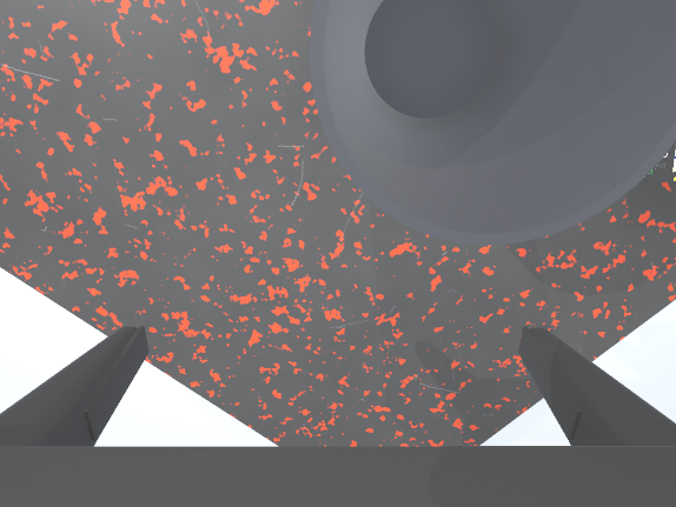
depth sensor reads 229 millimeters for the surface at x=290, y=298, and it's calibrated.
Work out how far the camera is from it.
From what you told me, 229 millimeters.
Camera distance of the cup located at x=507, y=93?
It's 167 millimeters away.
